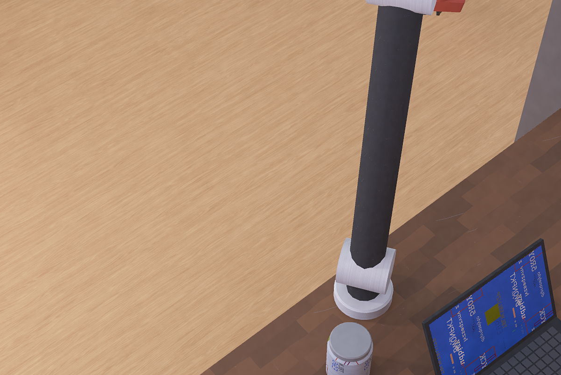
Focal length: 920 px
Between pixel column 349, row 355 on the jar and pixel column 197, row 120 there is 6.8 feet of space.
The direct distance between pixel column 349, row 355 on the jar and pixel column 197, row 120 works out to 6.8 feet.
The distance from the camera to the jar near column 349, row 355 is 6.8 feet.
